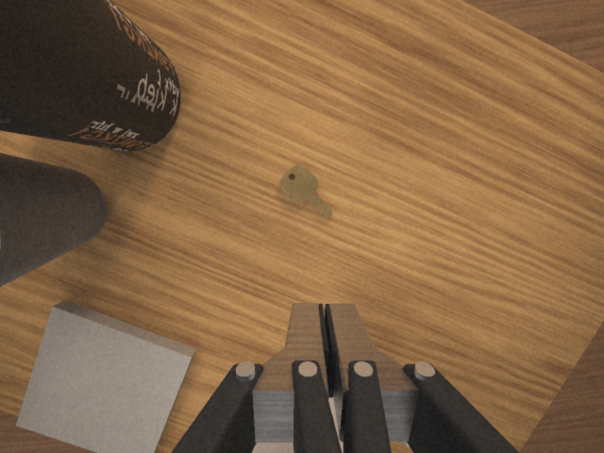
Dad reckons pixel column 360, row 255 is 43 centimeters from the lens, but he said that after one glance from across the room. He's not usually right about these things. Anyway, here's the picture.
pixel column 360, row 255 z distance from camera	18.8 centimeters
